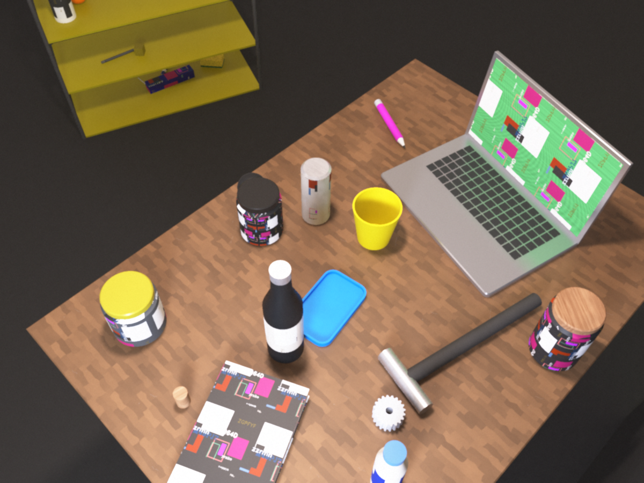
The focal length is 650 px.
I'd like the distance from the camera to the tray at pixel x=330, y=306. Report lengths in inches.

43.4 inches

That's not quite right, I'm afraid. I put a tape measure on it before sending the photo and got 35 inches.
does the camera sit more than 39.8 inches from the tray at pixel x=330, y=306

No

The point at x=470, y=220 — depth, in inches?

38.2 inches

